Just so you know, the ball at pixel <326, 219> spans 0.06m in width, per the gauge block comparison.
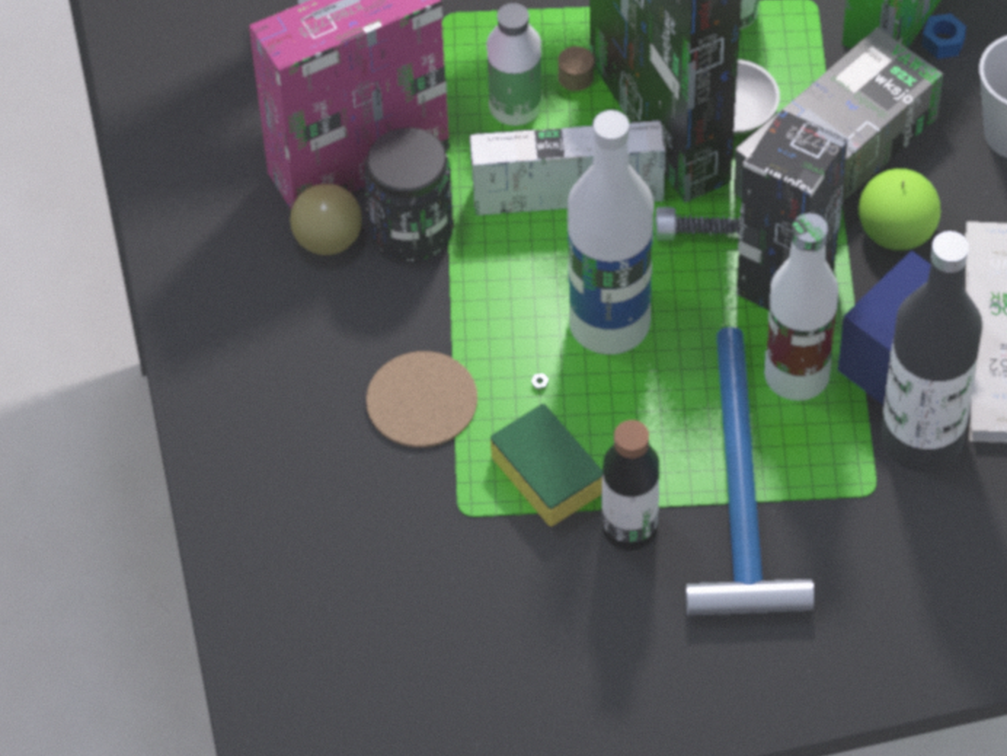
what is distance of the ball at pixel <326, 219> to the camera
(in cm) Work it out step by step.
Real size = 6.0 cm (your figure)
Edge pixels: (291, 219), (361, 219)
Size in pixels = 361 - 291 = 70 px
Focal length ≈ 3290 px
Distance from the camera = focal length * real size / size in pixels = 3290 * 6.0 / 70 = 282.0 cm
